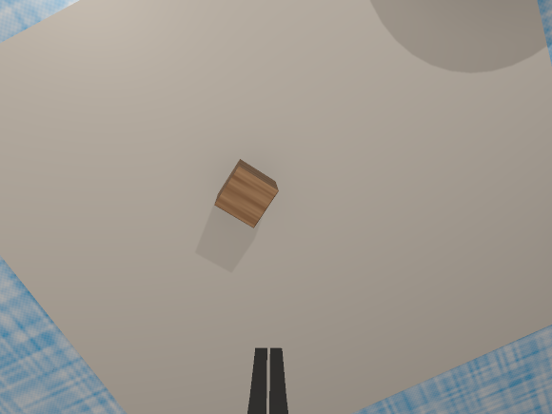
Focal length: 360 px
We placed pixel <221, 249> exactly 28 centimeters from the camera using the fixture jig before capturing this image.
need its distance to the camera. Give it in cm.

28 centimeters

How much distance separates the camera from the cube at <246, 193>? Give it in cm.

Around 23.7 centimeters

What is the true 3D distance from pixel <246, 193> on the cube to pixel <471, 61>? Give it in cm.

Around 18.3 centimeters

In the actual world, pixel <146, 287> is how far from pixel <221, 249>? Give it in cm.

Around 6.7 centimeters

